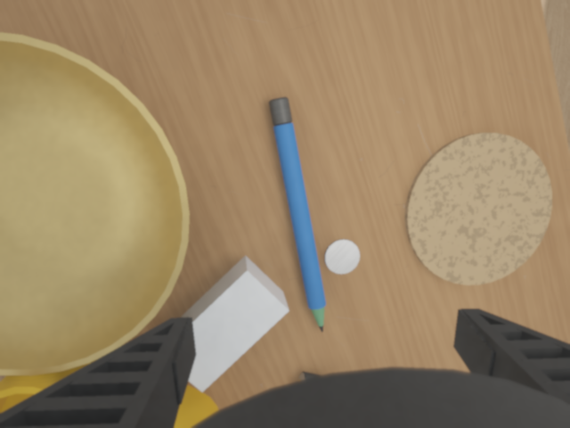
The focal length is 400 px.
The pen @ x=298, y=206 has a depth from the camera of 0.21 metres.
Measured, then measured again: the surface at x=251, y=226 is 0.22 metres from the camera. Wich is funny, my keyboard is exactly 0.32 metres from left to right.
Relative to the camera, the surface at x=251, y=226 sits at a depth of 0.22 metres.
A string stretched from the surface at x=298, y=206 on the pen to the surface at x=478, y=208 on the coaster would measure 0.11 metres.
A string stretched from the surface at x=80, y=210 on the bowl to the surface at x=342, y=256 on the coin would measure 0.14 metres.
